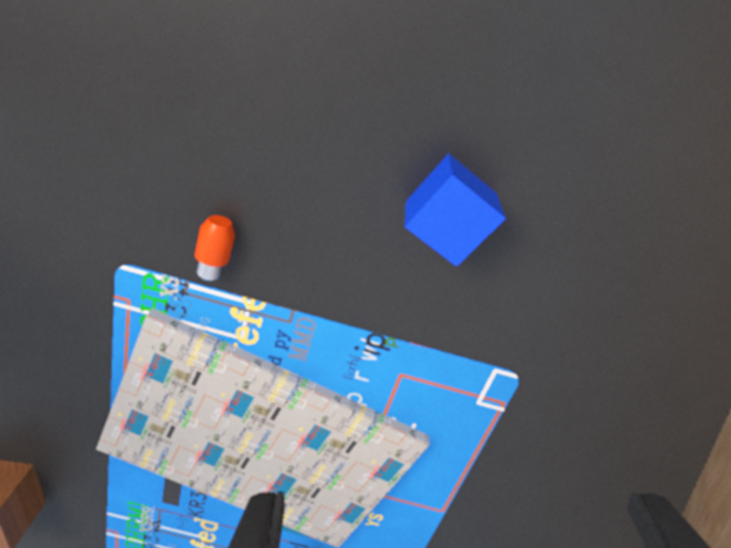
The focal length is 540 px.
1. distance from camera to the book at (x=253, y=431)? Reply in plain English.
In camera coordinates, the book at (x=253, y=431) has a depth of 39.7cm.
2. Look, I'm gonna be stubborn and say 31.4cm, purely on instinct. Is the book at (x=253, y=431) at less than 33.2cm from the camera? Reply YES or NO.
NO
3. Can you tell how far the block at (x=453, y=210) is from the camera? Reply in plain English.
The depth at the block at (x=453, y=210) is 27.3cm.
